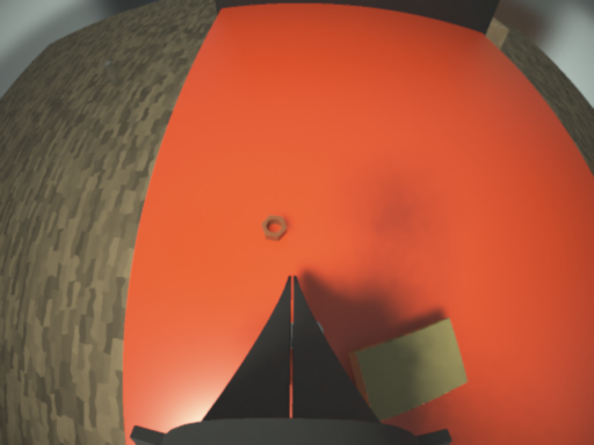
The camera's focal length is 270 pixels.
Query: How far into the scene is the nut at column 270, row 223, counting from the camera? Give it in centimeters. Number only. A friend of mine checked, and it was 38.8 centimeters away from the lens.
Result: 38.8
